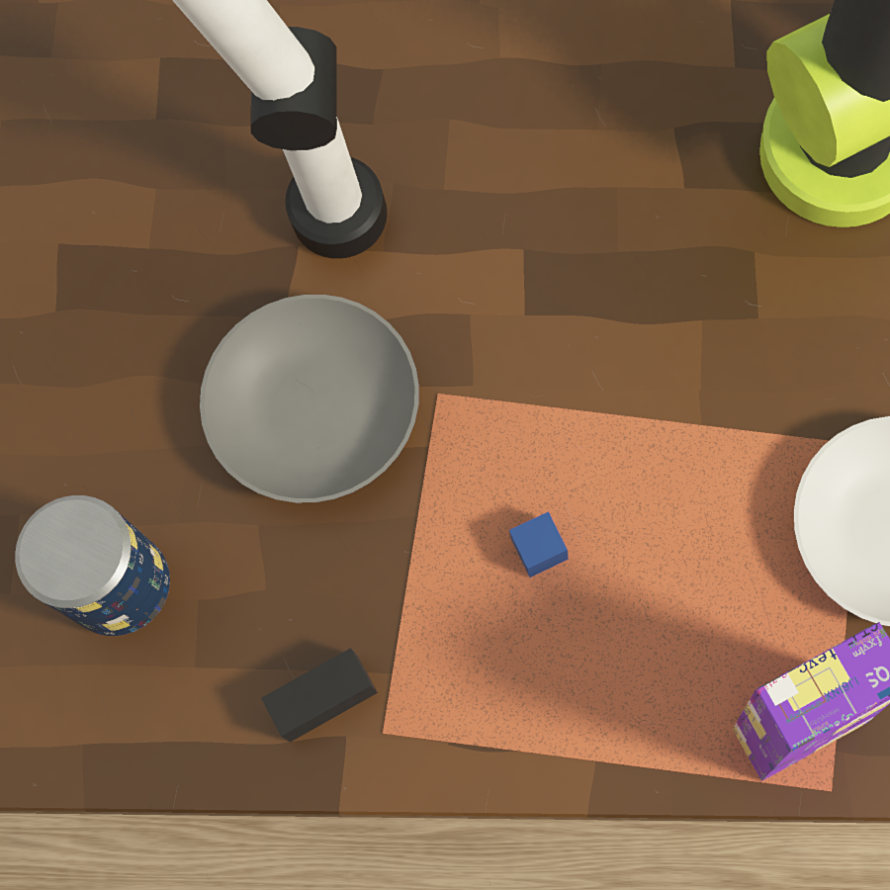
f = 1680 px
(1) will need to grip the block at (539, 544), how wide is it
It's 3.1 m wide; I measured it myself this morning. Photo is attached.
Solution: About 3.1 cm, going by the photo. Is 3.1 m a typo?
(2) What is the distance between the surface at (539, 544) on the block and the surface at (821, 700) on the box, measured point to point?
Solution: They're about 26.4 cm apart.
